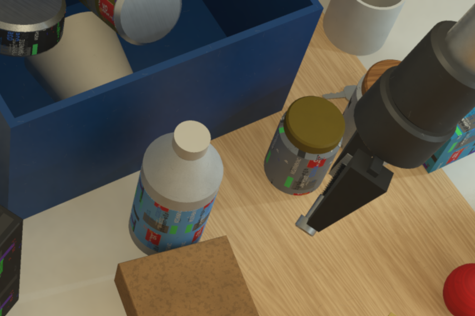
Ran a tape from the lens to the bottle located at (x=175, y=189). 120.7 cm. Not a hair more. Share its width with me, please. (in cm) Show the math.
Distance = 120.7 cm (given)
Edge pixels: (138, 180), (215, 198)
Size in the image = √((215 − 138)² + (198 − 180)²) = 79 px
Focal length ≈ 1160 px
Real size = distance × size in the image ÷ focal length = 120.7 × 79 ÷ 1160 = 8.2 cm
